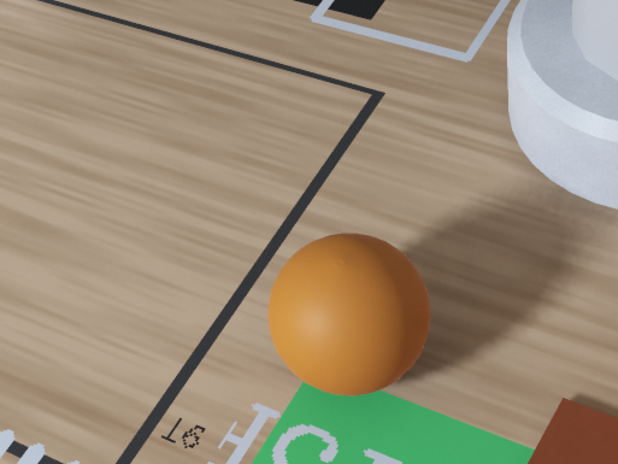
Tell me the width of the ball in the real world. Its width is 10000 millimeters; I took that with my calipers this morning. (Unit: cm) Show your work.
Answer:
10000 millimeters can't be right, so I'll go by the picture.
Depth ~ 36.2 cm
Endpoints: (268, 314), (430, 314)
Apparent size = 430 - 268 = 162 px
Focal length ~ 1400 px
Actual size = depth * apparent size / focal length = 36.2 * 162 / 1400 = 4.2 cm
